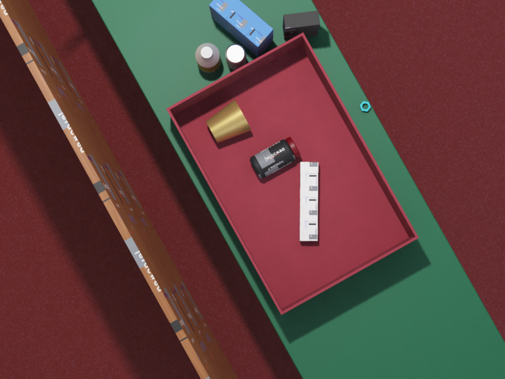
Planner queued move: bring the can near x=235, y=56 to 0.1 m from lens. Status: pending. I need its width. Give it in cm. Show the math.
Depth ≈ 384.6 cm
Endpoints: (226, 58), (245, 55)
Apparent size = √((245 - 226)² + (58 - 55)²) = 19 px
Focal length ≈ 1490 px
True size = depth · apparent size / focal length = 384.6 · 19 / 1490 = 4.9 cm
